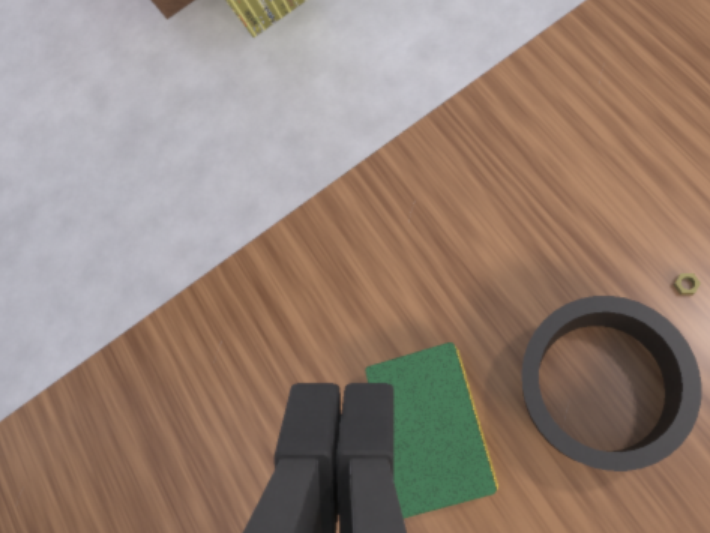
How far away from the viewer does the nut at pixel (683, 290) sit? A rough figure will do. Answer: 0.38 m
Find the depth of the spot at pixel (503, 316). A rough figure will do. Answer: 0.42 m
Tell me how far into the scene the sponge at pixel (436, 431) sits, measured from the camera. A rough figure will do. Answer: 0.38 m
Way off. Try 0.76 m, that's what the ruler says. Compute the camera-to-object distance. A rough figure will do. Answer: 0.76 m
